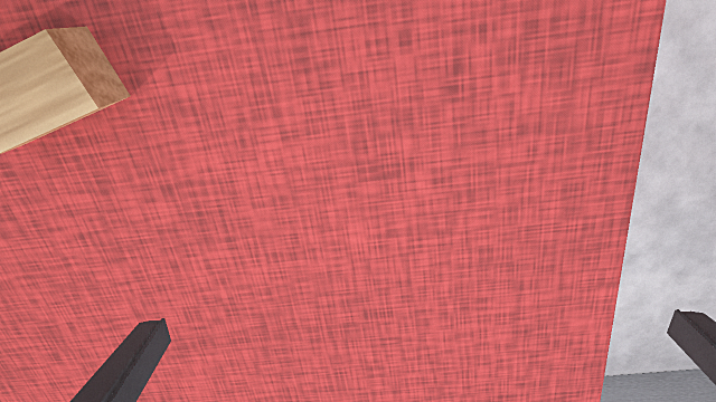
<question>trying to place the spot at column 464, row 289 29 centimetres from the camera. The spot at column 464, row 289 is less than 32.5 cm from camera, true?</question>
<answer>yes</answer>
